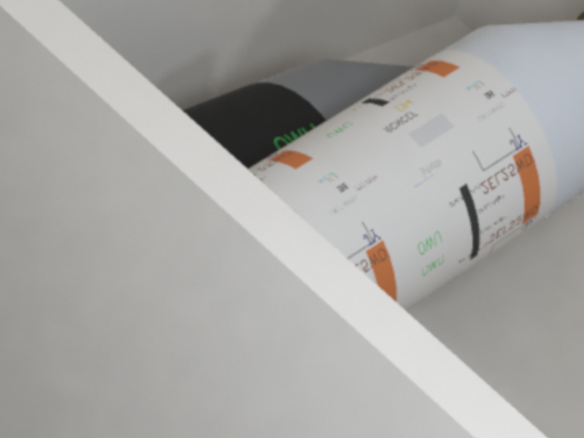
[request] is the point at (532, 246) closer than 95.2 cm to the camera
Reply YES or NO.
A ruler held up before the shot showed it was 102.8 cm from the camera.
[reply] NO
